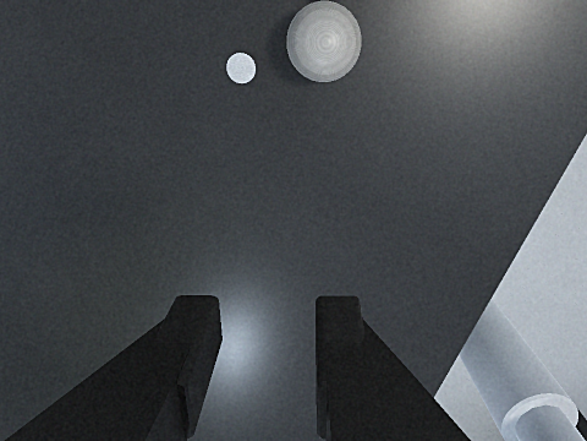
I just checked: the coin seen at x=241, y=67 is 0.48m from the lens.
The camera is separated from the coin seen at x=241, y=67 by 0.48m.
